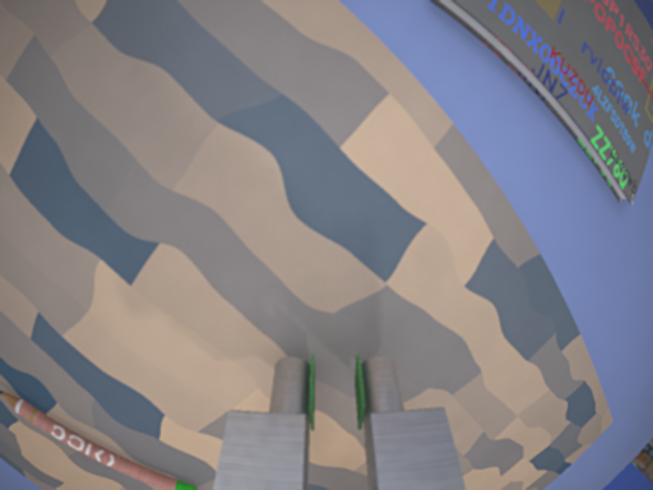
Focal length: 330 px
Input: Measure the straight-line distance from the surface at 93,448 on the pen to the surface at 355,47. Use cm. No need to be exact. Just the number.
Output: 21
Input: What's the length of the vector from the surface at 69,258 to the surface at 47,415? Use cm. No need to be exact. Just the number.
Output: 10
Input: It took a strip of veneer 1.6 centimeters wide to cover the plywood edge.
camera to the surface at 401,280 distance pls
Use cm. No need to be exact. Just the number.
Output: 12
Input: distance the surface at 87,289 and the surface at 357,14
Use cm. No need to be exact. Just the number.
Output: 14
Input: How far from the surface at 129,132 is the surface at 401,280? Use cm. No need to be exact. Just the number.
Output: 11
